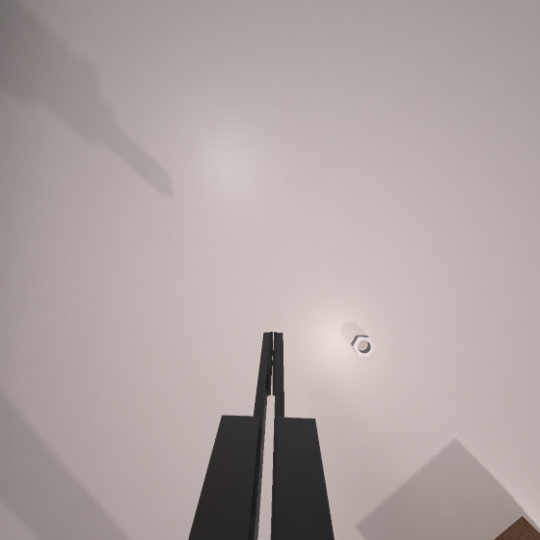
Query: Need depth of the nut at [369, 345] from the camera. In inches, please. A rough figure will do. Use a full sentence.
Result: Along the camera's viewing axis, the nut at [369, 345] is 10 in out.
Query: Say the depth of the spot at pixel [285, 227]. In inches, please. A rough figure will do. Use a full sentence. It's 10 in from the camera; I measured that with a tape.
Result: The camera sees the spot at pixel [285, 227] at a depth of 10 in.
